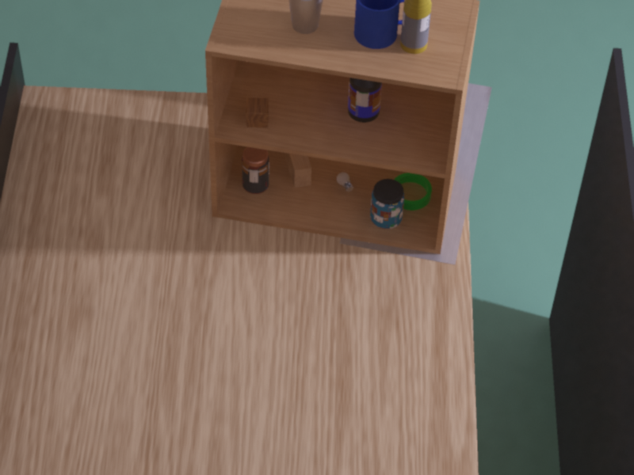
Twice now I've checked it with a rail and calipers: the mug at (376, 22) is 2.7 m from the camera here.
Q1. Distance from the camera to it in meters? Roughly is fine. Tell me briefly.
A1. The answer is 2.7 m.

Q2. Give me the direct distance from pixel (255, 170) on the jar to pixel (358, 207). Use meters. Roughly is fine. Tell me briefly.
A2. 0.2 m

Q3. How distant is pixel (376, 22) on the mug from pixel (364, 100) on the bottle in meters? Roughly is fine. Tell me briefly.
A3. It comes to 0.2 m.

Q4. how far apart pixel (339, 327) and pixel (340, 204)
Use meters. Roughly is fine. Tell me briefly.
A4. Straight line: 0.3 m.

